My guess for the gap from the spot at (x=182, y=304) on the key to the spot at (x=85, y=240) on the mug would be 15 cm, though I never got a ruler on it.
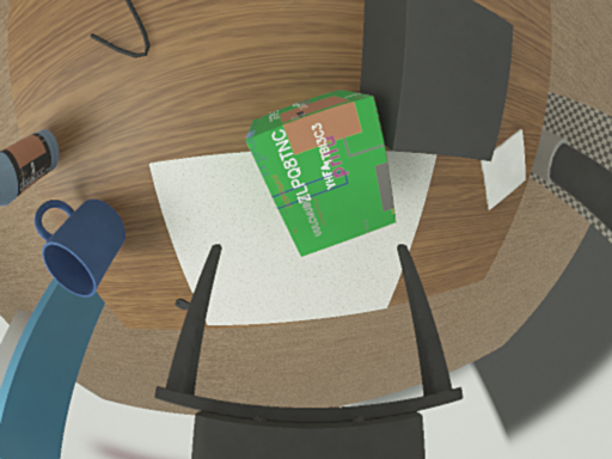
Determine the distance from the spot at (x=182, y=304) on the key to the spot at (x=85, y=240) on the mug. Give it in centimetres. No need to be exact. Approximately 18 cm
